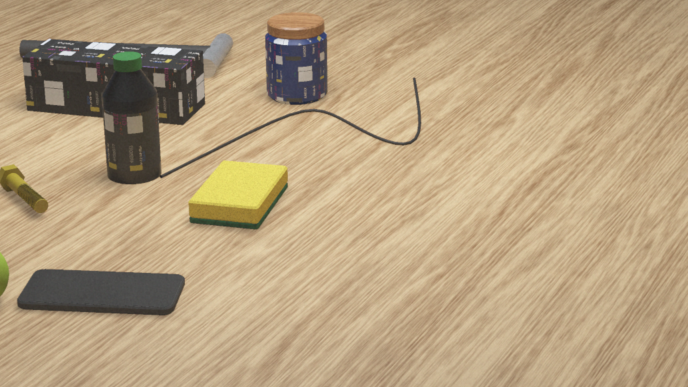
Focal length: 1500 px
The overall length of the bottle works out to 0.14 m.
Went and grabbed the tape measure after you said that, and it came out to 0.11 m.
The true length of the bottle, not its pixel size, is 0.11 m.
